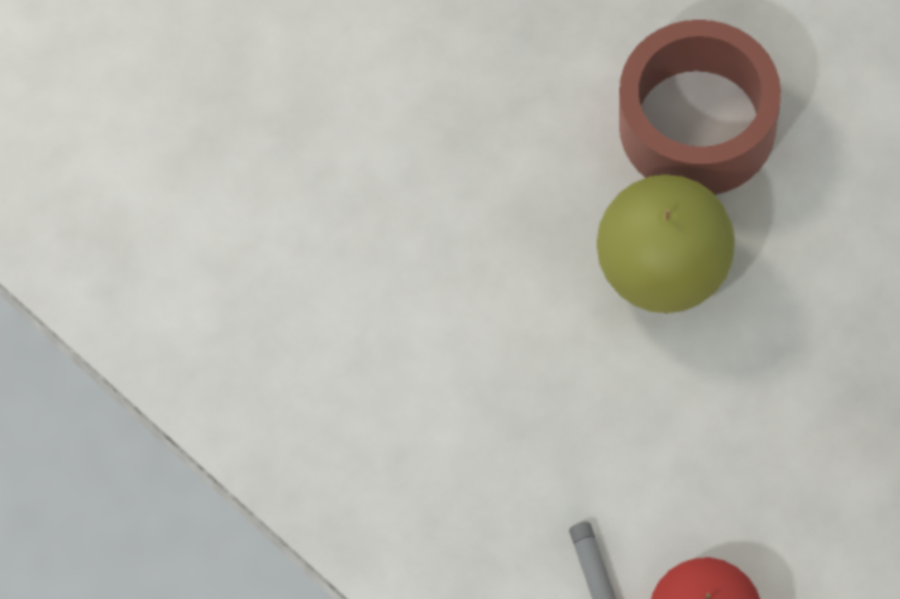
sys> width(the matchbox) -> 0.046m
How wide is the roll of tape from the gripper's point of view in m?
0.1
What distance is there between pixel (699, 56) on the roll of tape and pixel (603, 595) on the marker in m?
0.4
